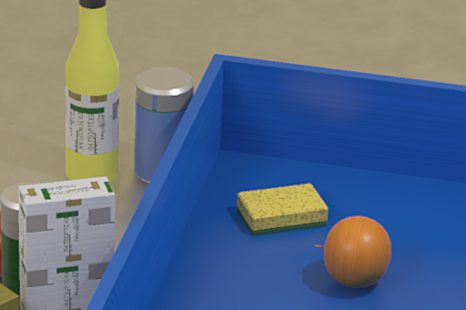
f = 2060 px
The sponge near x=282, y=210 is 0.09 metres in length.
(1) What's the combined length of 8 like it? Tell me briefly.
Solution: That would be 0.72 metres.
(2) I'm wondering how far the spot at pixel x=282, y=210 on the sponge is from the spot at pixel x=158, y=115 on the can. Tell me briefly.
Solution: 0.17 metres
